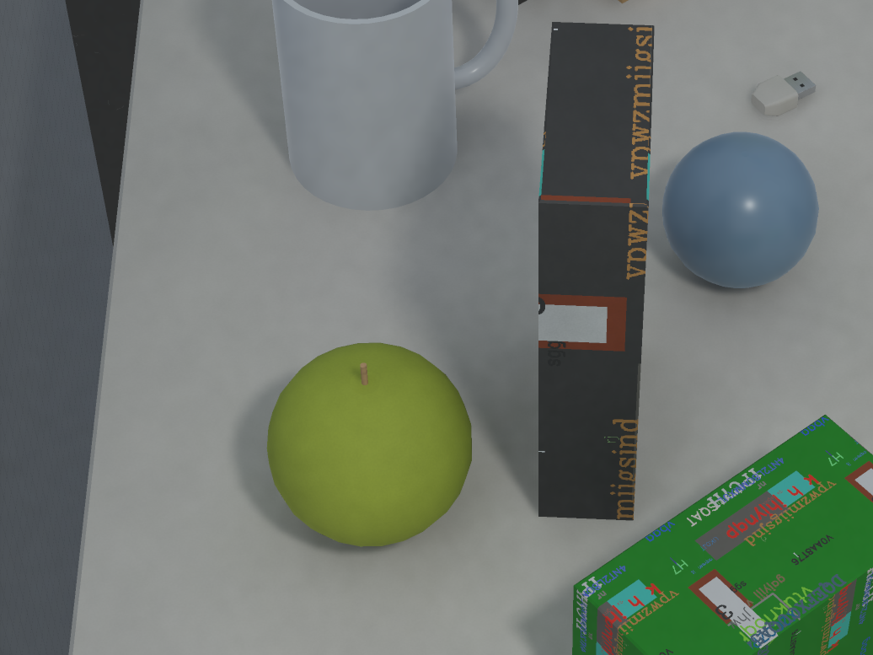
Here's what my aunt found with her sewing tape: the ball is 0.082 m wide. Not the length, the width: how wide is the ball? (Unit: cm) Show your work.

True size ≈ 8.2 cm (your figure)
Answer: 8.2 cm
